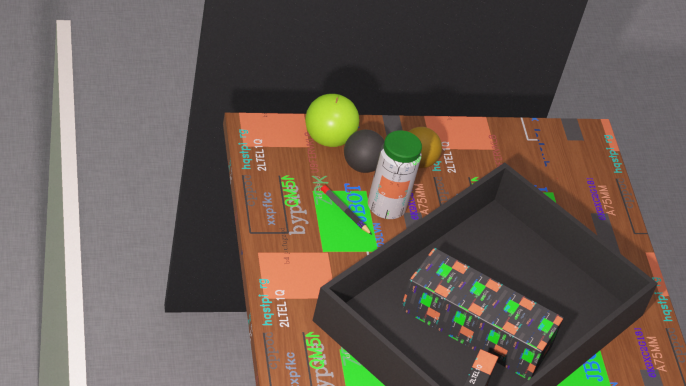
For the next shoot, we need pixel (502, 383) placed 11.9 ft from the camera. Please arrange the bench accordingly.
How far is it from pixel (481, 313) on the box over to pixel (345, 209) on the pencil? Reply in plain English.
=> Straight-line distance, pixel (481, 313) on the box to pixel (345, 209) on the pencil: 1 ft.
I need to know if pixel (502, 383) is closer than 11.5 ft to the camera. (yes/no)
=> Yes
